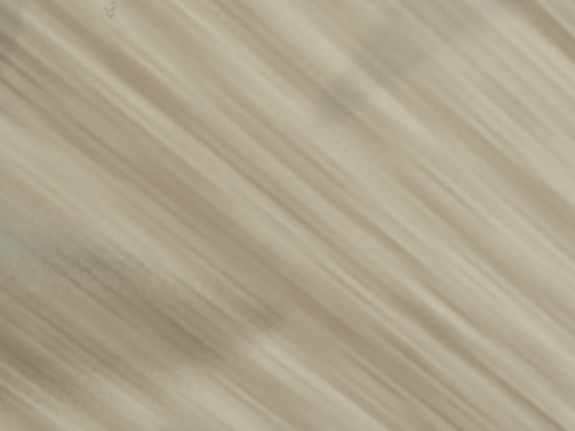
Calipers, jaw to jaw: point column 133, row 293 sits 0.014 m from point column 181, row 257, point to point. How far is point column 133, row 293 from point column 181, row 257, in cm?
1.4 cm
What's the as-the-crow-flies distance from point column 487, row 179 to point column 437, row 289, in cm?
2.7 cm
